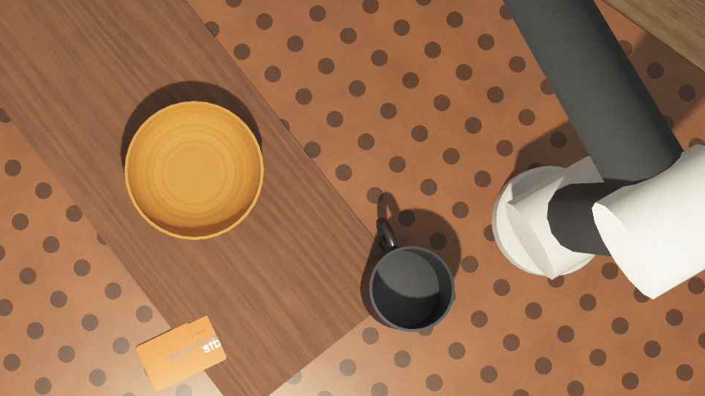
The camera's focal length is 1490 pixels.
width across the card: 5 cm.
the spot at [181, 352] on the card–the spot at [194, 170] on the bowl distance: 20 cm.
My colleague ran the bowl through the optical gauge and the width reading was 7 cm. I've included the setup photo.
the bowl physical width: 7 cm.
